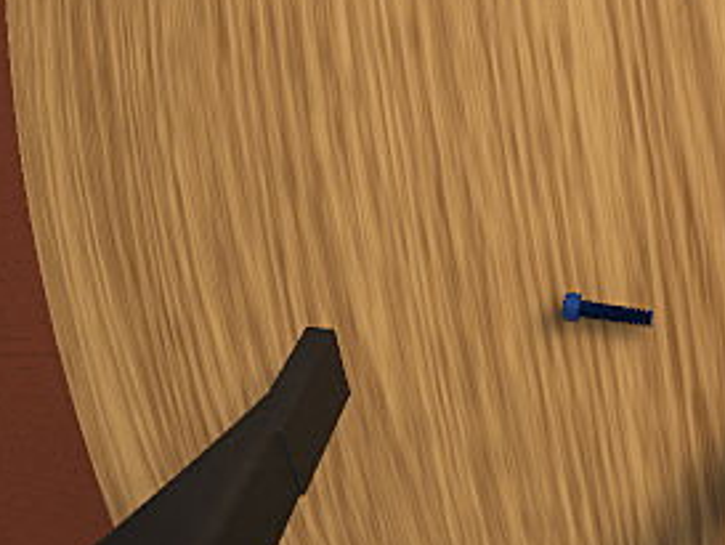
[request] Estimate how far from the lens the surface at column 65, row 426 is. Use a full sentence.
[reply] The scene depth at the surface at column 65, row 426 is 1595 mm.
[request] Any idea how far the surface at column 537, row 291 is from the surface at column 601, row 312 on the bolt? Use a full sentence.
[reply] Between the surface at column 601, row 312 on the bolt and the surface at column 537, row 291, the distance is 16 mm.
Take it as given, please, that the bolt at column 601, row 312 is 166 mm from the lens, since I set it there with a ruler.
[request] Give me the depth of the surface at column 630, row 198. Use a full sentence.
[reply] The camera is separated from the surface at column 630, row 198 by 162 mm.
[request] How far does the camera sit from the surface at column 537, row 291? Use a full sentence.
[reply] The z-distance from the camera to the surface at column 537, row 291 is 177 mm.
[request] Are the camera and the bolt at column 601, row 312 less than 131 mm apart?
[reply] no
